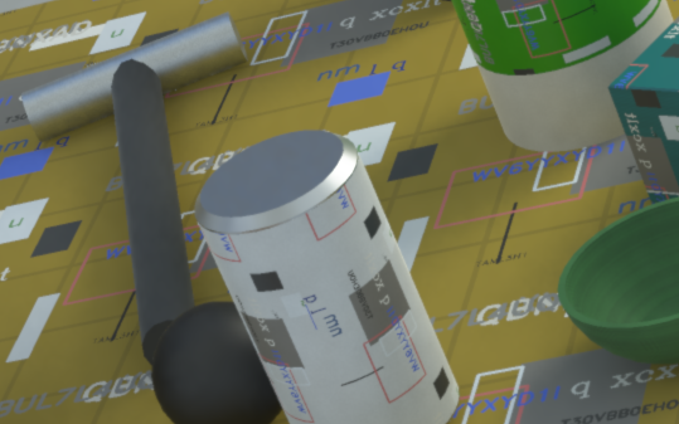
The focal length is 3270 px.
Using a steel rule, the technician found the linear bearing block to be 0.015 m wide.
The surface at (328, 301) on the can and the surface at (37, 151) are 0.43 m apart.
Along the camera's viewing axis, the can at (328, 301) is 1.22 m out.
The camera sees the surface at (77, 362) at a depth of 1.42 m.
